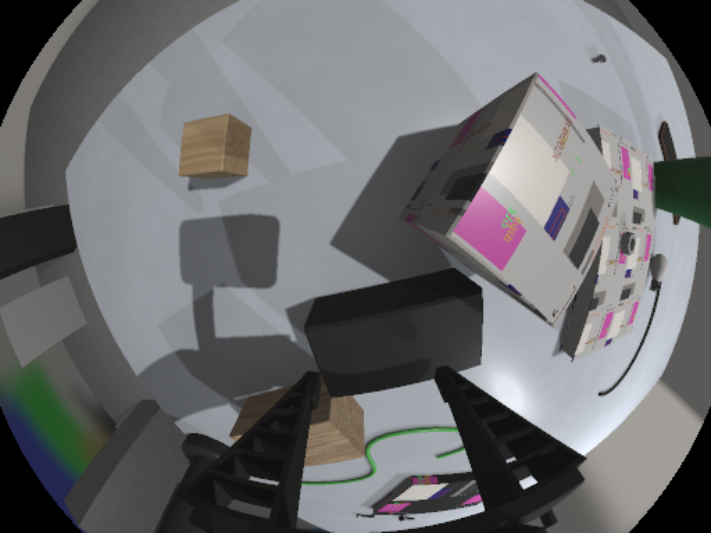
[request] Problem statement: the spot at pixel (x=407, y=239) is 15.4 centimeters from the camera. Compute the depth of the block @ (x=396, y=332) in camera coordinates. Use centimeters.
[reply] 12.1 centimeters
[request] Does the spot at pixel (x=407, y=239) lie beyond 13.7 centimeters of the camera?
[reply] yes
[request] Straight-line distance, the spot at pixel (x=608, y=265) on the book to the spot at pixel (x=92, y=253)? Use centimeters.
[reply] 55.5 centimeters
